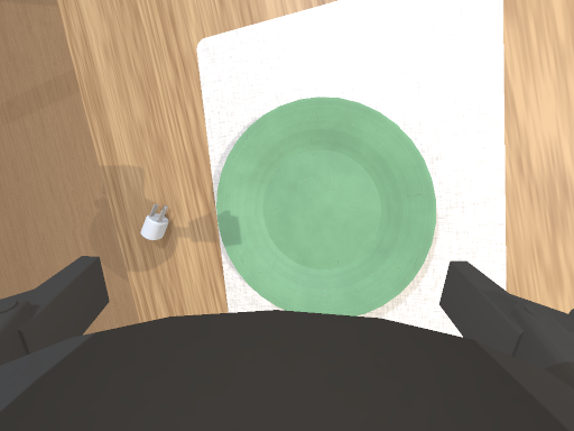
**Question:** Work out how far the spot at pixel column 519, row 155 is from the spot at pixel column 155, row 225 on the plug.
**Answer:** ~38.2 centimeters

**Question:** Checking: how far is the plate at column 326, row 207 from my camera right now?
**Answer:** ~32.8 centimeters

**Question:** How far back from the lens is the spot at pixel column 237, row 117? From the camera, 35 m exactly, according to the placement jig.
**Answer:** It looks closer to 35.1 centimeters, so I'd double-check that 35 m.

